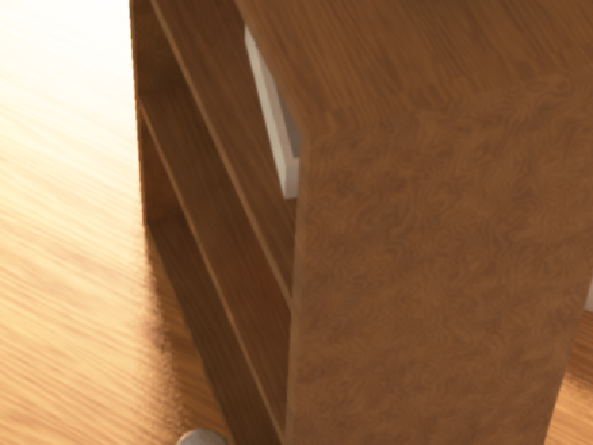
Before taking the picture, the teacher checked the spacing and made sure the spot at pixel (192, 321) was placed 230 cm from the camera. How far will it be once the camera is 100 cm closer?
That would be 130 cm.
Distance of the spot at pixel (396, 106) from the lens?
The depth is 145 cm.
